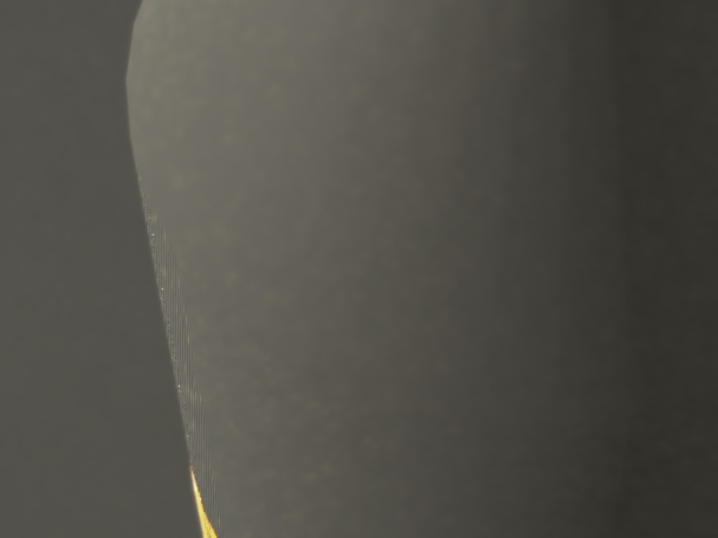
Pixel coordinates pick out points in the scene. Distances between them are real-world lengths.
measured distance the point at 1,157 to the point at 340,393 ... 309mm
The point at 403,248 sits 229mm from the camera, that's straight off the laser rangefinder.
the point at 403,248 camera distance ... 229mm
